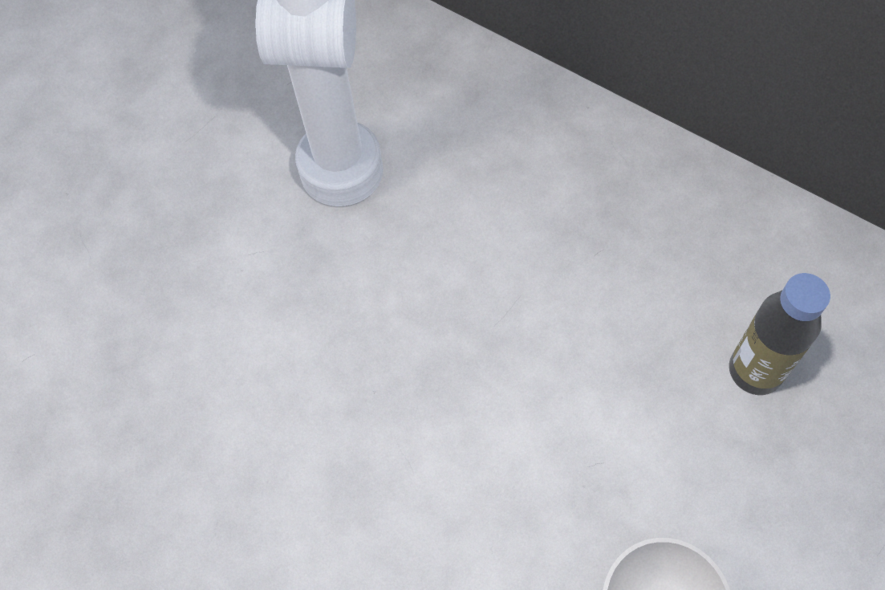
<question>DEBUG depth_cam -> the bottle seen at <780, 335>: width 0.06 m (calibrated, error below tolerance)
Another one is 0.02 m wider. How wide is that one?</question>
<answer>0.08 m</answer>
